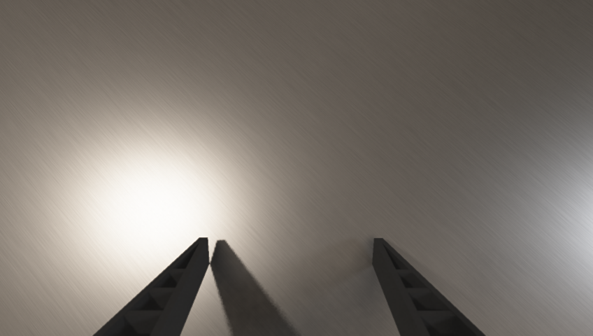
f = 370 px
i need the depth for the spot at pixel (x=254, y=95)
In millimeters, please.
173
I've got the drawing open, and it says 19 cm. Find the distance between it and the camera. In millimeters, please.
190
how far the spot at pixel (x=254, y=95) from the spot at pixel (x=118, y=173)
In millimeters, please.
79
